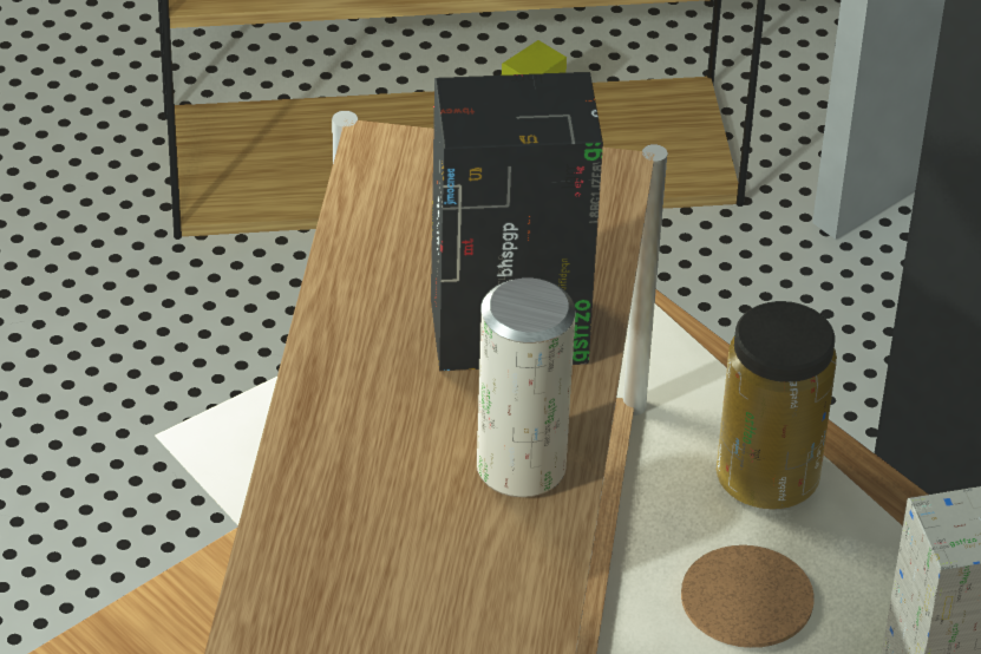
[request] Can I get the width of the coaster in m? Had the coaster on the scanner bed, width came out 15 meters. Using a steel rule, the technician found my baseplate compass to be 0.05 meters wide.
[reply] I think there's been a mix-up: it looks like 0.09 meters, not 15 meters.
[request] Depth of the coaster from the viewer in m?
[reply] ~2.21 meters
